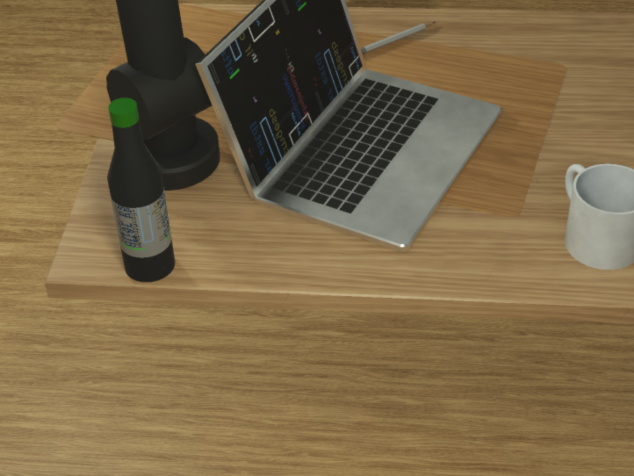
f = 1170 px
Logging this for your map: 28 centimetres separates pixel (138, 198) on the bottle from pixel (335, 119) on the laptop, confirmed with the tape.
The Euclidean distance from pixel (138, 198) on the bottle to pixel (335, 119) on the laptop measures 28 centimetres.
